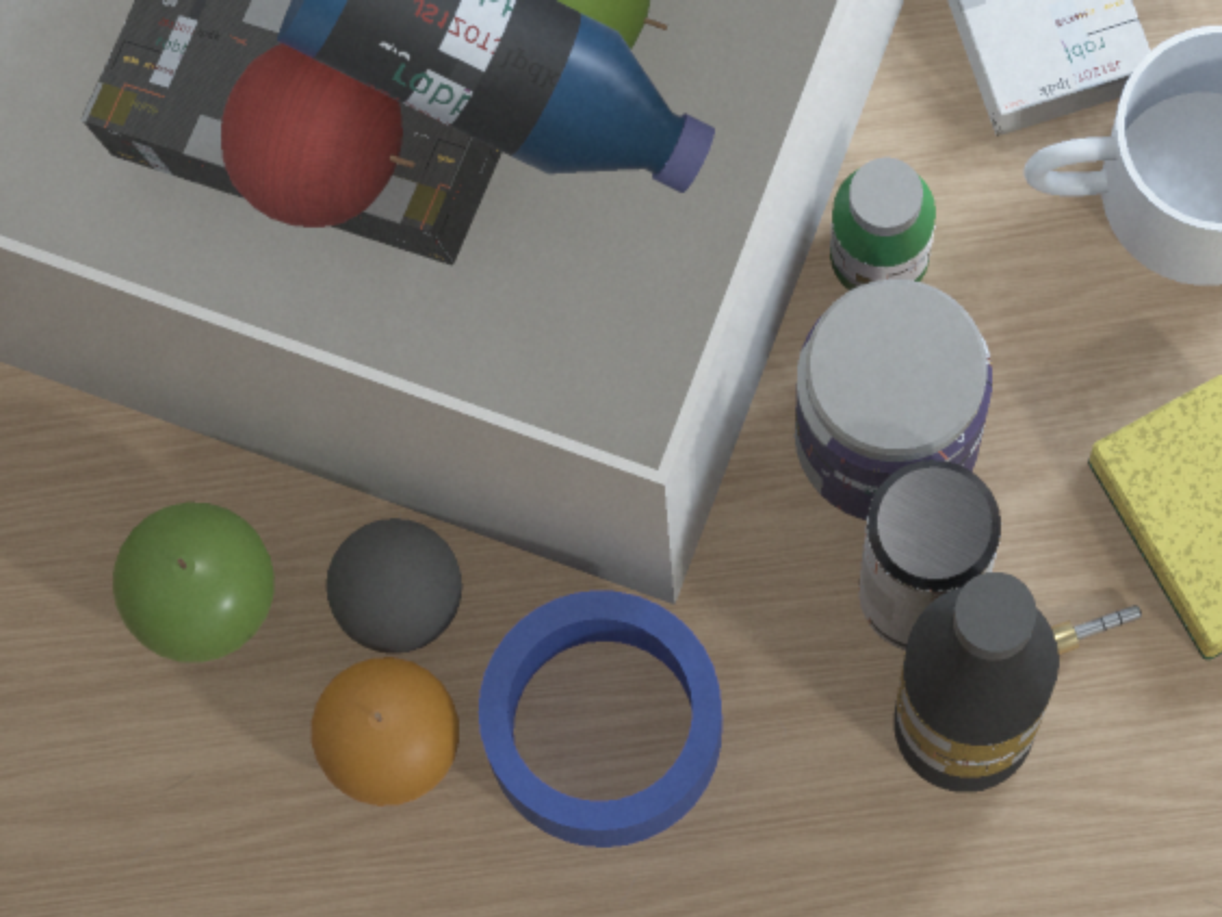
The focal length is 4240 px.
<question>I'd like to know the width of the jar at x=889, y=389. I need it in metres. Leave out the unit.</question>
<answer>0.08</answer>
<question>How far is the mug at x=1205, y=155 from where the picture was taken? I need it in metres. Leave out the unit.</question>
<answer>1.83</answer>
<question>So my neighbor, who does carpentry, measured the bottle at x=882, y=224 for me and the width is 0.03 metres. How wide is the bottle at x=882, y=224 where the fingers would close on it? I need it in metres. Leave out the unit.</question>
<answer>0.03</answer>
